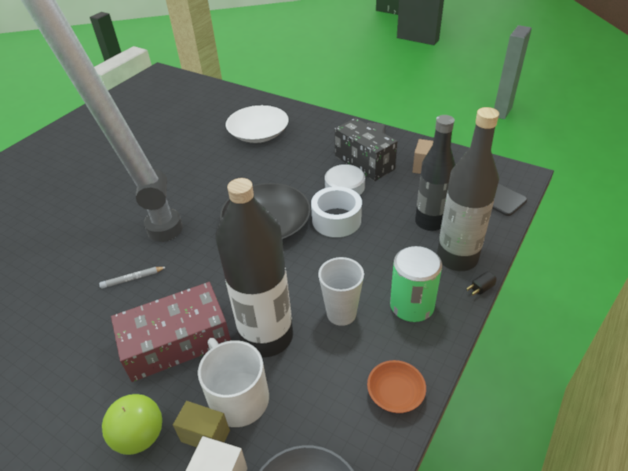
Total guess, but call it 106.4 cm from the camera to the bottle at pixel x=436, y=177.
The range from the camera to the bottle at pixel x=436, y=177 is 92.5 cm.
